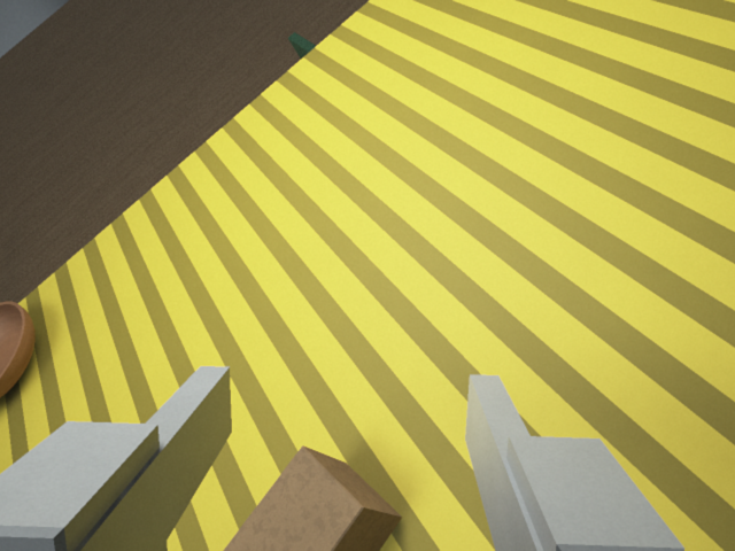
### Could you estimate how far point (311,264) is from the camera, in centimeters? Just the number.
38.9

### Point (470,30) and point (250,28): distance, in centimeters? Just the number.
226.3

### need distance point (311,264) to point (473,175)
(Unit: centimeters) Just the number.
14.2

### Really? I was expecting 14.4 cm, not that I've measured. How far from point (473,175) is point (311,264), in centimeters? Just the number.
14.2

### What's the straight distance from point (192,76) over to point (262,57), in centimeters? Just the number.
41.8

